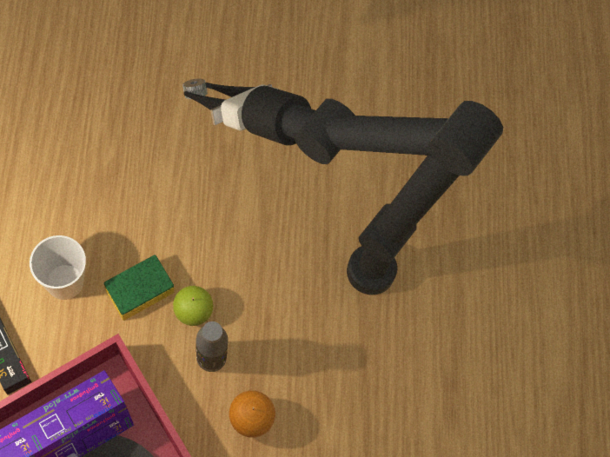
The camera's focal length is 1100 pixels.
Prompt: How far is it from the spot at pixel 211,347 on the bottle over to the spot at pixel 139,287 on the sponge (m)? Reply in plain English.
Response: They're about 0.19 m apart.

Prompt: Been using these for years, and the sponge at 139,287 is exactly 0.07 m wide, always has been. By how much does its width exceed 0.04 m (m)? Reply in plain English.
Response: That would be 0.03 m.

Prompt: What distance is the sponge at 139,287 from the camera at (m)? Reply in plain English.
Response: 1.79 m.

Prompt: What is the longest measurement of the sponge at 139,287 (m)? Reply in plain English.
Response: 0.1 m end to end.

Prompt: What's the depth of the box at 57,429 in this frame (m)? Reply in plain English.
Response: 1.64 m.

